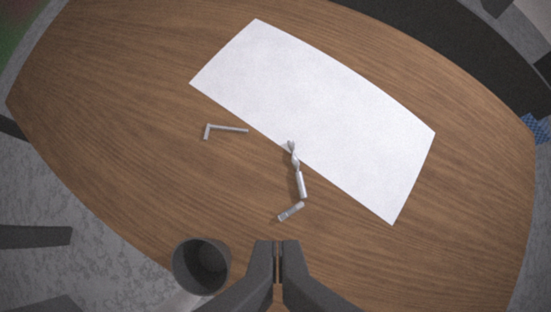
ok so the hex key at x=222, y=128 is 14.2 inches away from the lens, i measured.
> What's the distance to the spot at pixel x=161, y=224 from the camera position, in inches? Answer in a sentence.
The depth is 13 inches.
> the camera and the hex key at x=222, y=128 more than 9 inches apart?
Yes.
